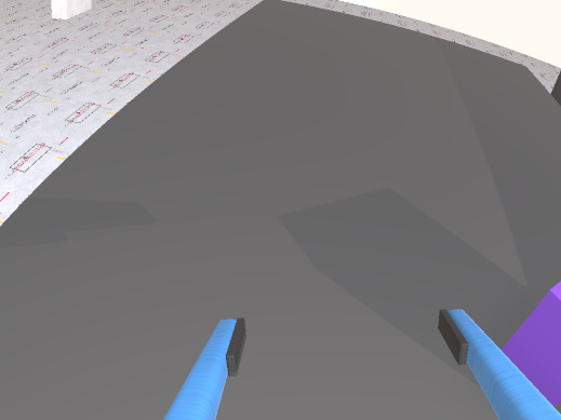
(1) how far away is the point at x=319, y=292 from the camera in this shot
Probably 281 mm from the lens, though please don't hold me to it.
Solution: Roughly 230 mm.
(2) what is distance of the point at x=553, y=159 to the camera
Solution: Roughly 411 mm.
